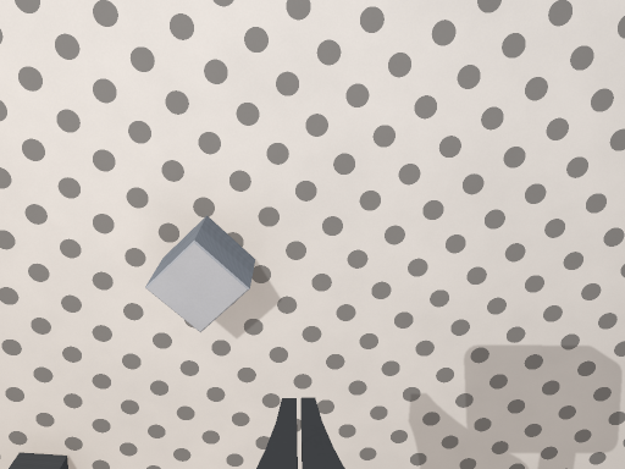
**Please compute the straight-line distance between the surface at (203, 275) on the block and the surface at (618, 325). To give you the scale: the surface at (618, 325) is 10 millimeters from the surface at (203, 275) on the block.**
Roughly 231 millimeters. The 10 millimeters figure must have the wrong number or unit.

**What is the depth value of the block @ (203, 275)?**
approx. 225 millimeters

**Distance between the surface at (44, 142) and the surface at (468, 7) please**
approx. 203 millimeters

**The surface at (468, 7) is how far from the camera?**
approx. 217 millimeters

